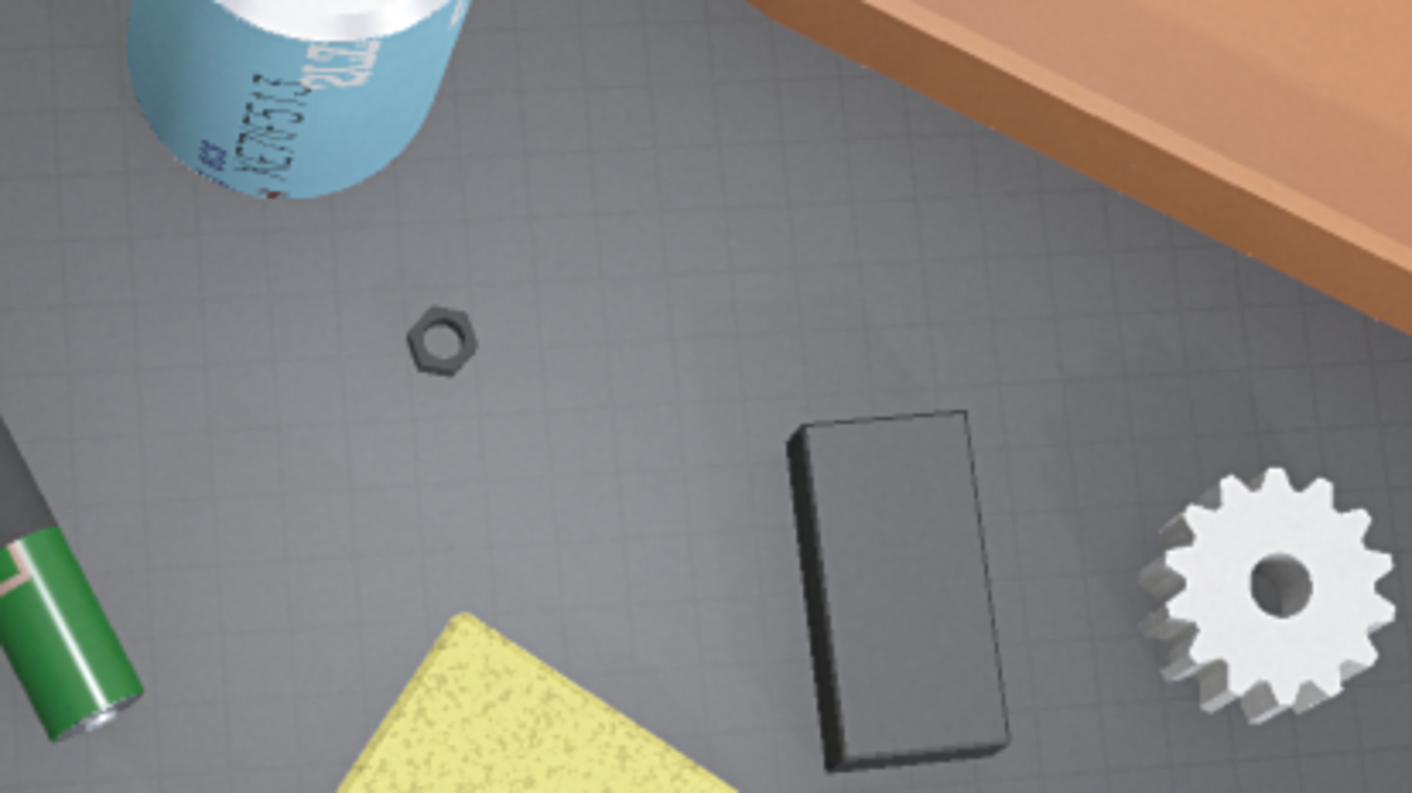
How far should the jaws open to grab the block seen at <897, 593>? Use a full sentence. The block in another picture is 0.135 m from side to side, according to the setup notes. The true width of the block seen at <897, 593> is 0.038 m.
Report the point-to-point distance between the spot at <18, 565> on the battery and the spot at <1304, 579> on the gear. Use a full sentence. Going straight from the spot at <18, 565> on the battery to the spot at <1304, 579> on the gear covers 0.265 m.
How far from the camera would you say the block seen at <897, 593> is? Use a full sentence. The distance between the lens and the block seen at <897, 593> is 0.948 m.
